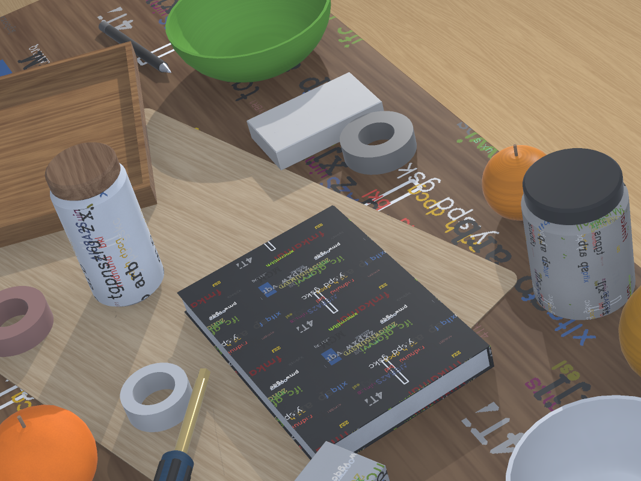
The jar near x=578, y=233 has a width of 7.3 centimetres.
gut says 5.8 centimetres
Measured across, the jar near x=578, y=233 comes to 7.3 centimetres.
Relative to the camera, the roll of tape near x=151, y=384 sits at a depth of 101.1 centimetres.
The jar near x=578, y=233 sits 93.2 centimetres from the camera.
